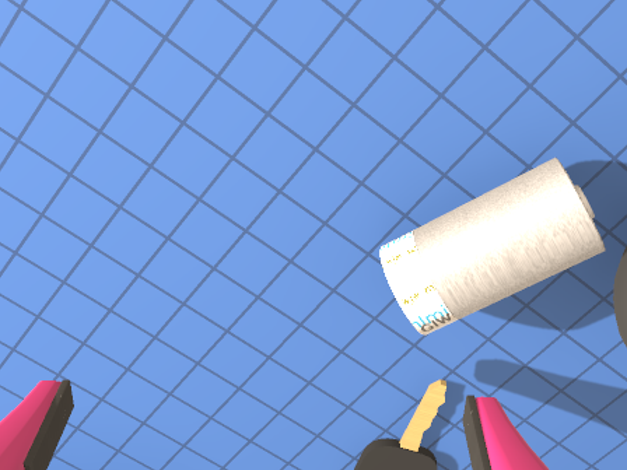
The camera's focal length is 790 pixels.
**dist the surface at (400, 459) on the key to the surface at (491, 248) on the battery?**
3.7 inches.

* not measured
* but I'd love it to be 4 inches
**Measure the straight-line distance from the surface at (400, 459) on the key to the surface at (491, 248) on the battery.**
3.7 inches.

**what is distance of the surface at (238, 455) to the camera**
10.1 inches.

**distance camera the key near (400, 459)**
9.8 inches.

